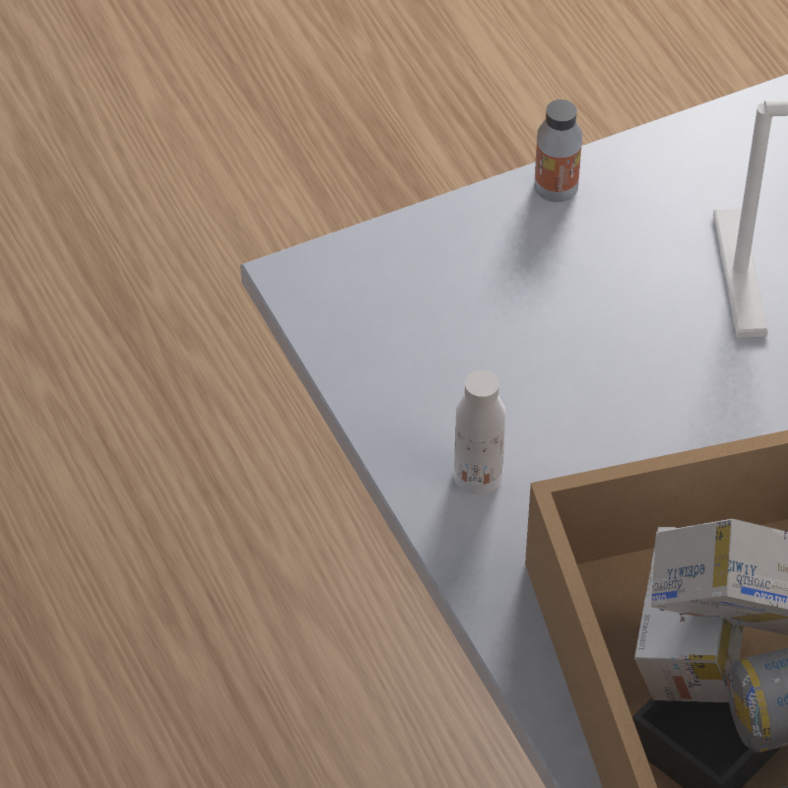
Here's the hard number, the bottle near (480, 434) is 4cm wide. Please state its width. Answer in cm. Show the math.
Physical size = 4.0 cm (from the question)
So the width is 4.0 cm.
